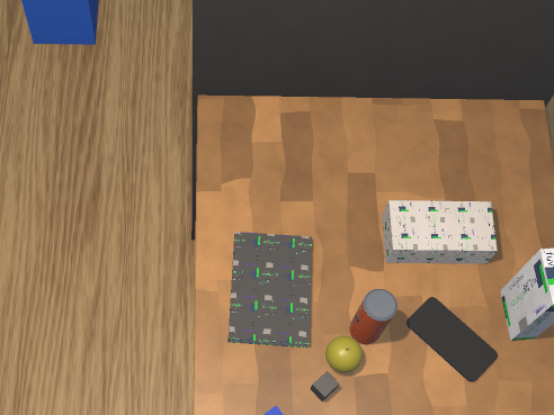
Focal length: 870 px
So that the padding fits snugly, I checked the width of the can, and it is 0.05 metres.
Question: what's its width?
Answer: That's given as 0.05 metres.

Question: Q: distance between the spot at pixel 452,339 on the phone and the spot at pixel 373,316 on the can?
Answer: Straight line: 0.2 metres.

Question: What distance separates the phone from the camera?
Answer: 1.44 metres from the camera.

